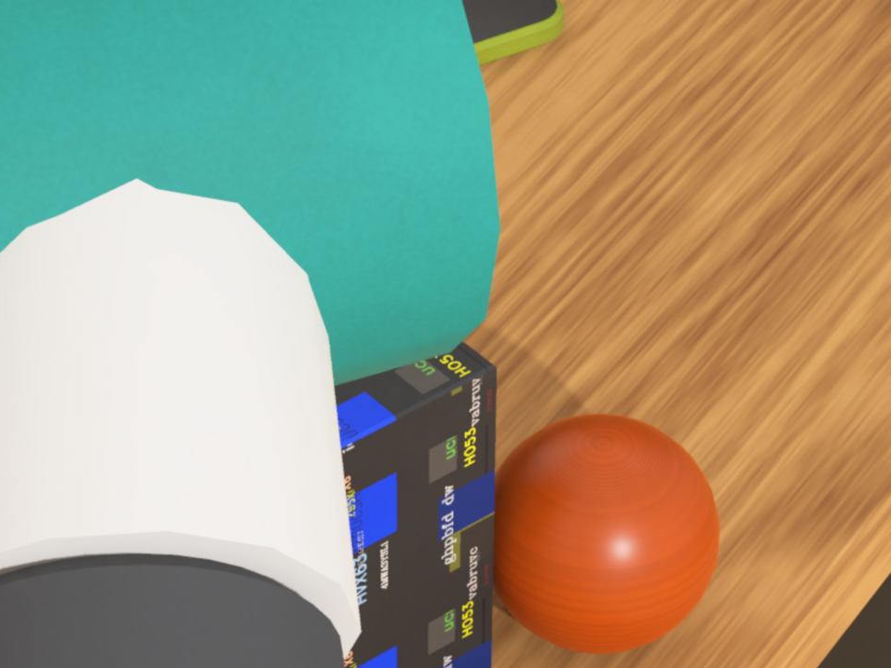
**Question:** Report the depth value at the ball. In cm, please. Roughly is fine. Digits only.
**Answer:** 94

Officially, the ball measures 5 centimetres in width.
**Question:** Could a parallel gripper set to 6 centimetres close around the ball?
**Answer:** yes

